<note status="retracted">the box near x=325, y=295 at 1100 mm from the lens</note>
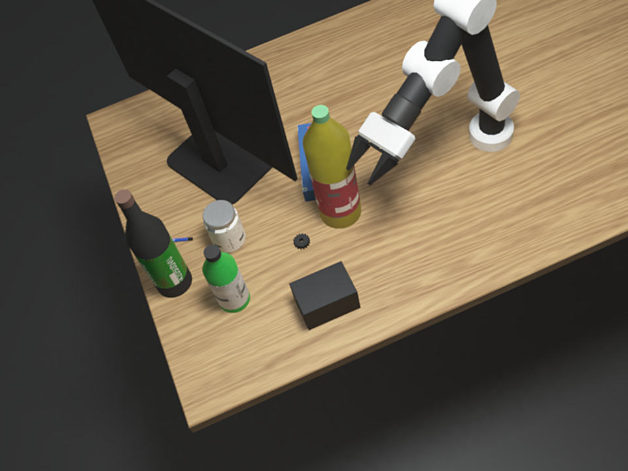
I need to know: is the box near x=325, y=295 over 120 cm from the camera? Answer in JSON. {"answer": true}
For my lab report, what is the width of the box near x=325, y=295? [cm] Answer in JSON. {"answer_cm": 11}
